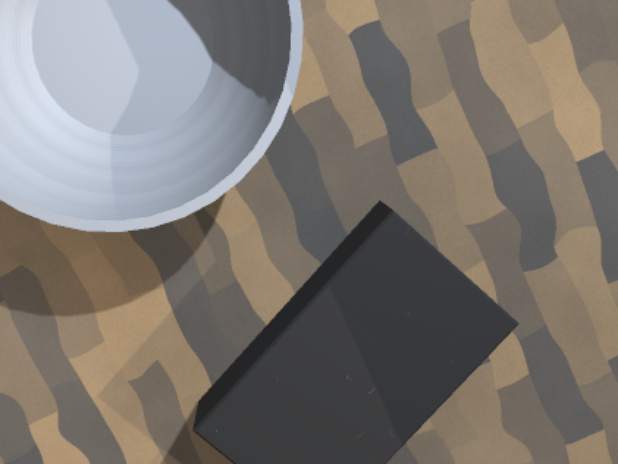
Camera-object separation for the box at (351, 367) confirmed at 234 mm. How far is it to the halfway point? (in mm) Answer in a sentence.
That would be 117 mm.
